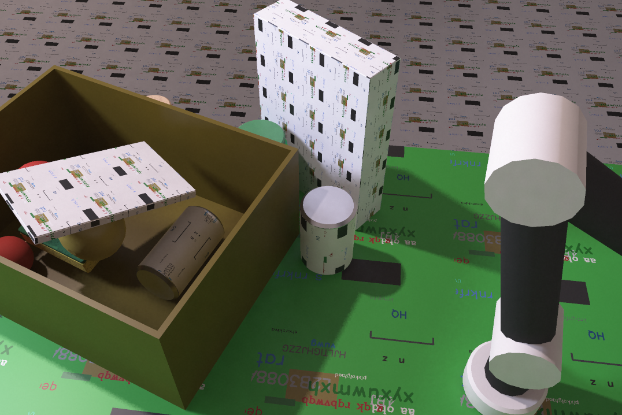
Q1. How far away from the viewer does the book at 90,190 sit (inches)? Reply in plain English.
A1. Looks like 29.2 inches.

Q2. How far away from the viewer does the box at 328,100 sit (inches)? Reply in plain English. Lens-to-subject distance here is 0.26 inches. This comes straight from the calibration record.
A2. 0.26 inches can't be right. It looks like about 30.5 inches.

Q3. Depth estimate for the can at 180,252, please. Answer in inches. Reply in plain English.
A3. Around 31.3 inches.

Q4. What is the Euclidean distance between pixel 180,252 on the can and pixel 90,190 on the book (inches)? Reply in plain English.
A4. Around 5.4 inches, point to point.

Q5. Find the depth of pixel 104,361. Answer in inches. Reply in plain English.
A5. Its depth is about 28.9 inches.

